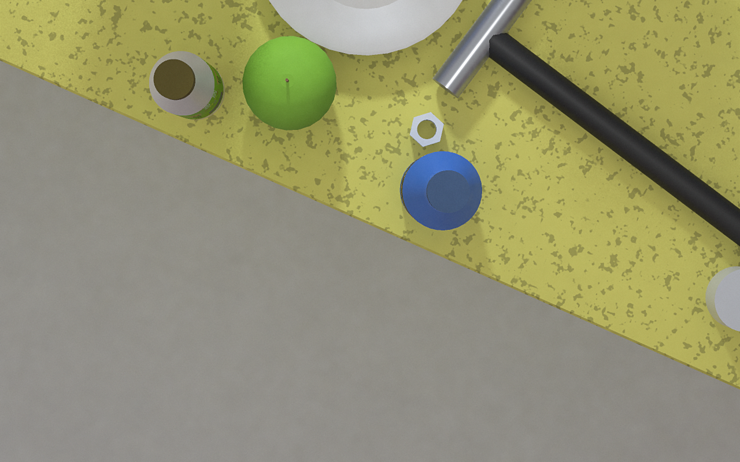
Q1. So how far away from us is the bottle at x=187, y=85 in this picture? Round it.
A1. 1.2 meters

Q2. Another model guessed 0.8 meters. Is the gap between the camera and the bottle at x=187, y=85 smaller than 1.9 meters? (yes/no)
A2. Yes

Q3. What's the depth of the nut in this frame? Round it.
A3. 1.3 meters

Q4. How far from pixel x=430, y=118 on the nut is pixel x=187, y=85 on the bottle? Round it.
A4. 0.2 meters

